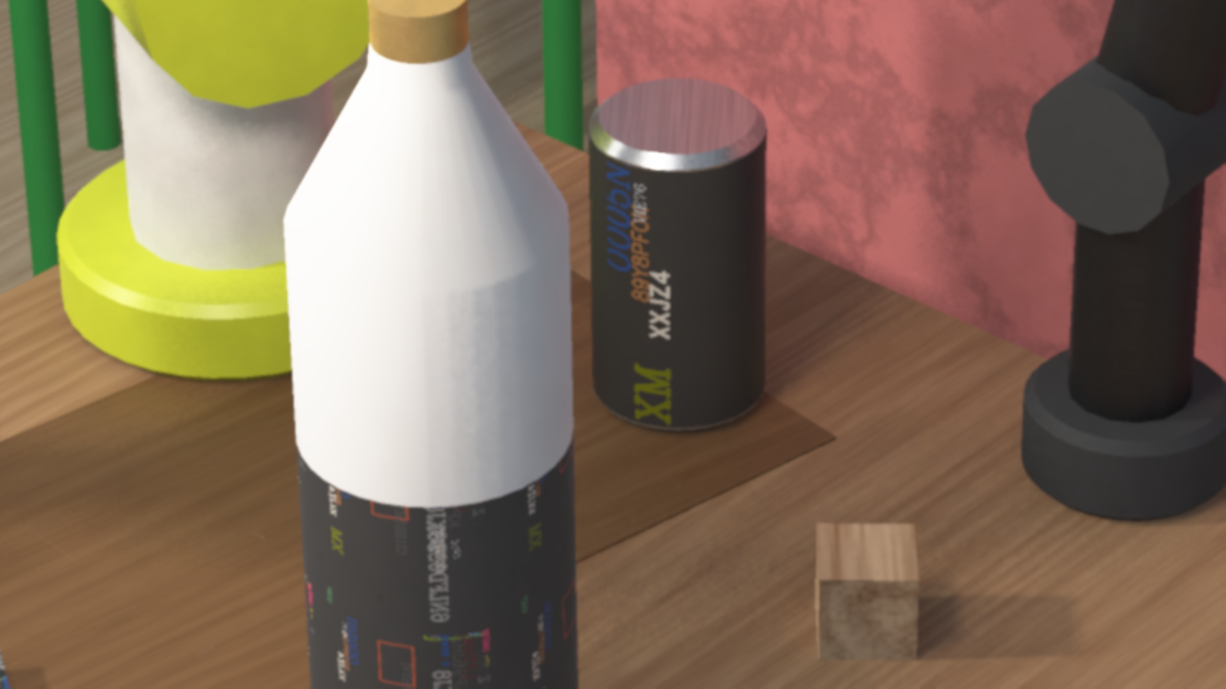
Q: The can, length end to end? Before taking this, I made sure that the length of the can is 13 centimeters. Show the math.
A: Real span ≈ 13.0 cm (given)
So the length is 13.0 cm.
